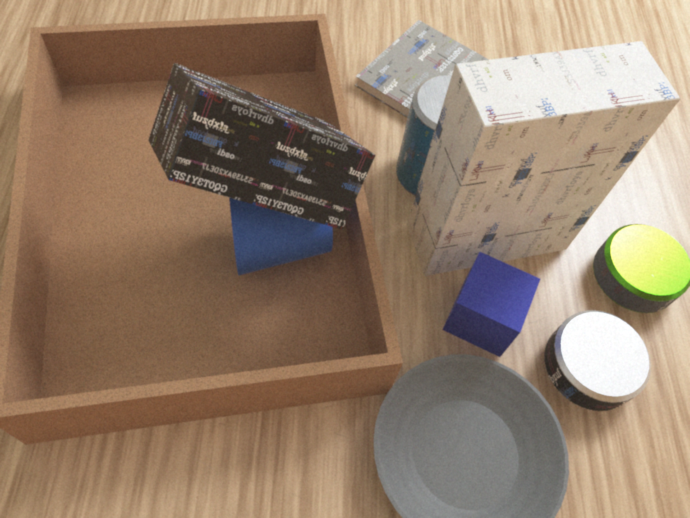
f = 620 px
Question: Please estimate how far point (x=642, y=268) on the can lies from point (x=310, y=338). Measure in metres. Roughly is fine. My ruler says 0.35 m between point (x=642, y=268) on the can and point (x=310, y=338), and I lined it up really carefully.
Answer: 0.35 m

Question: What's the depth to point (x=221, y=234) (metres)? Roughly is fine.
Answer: around 0.67 m

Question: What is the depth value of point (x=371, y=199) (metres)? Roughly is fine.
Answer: around 0.71 m

